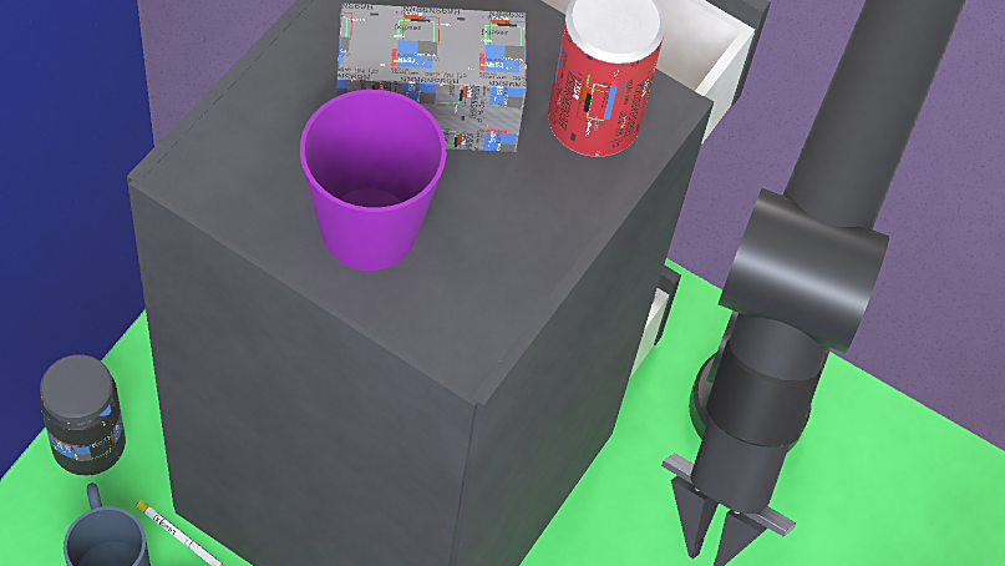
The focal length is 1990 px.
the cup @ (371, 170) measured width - 0.3 feet
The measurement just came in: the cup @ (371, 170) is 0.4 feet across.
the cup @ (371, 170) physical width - 0.4 feet
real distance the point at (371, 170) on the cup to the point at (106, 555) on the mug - 2.8 feet
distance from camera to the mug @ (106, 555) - 7.9 feet
